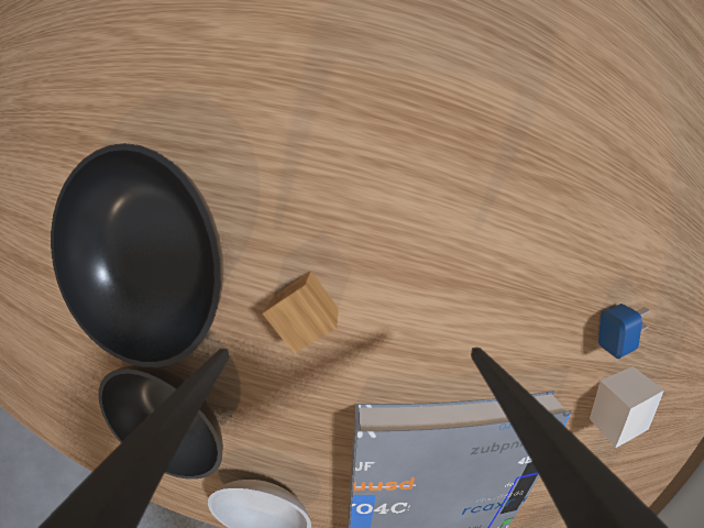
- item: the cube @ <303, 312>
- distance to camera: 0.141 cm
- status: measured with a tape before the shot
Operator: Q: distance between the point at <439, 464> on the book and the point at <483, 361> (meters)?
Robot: 0.105 m.
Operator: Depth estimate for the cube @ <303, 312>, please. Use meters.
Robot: Roughly 0.141 m. The 0.141 cm figure must have the wrong number or unit.
